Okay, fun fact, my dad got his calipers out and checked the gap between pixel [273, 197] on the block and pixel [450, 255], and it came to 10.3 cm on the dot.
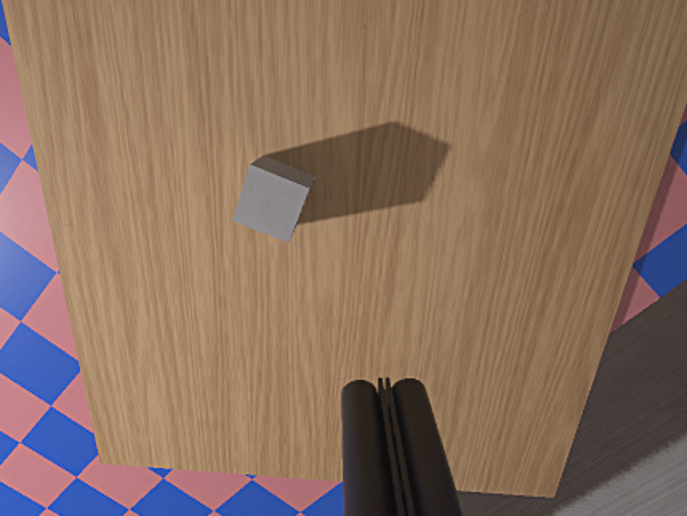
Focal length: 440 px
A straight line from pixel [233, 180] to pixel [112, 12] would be 9.2 cm long.
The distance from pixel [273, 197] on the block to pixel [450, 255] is 10.3 cm.
